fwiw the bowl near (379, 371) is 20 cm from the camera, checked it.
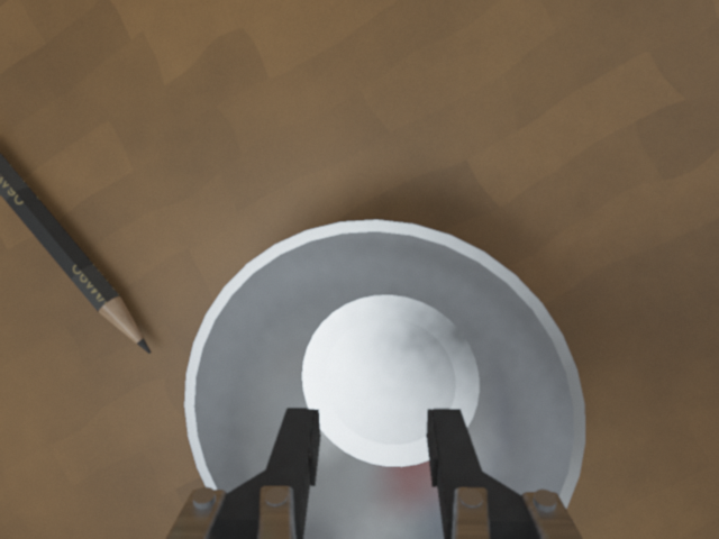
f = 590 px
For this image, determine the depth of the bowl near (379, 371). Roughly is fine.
20 cm.

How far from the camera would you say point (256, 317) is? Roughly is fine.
About 19 cm.

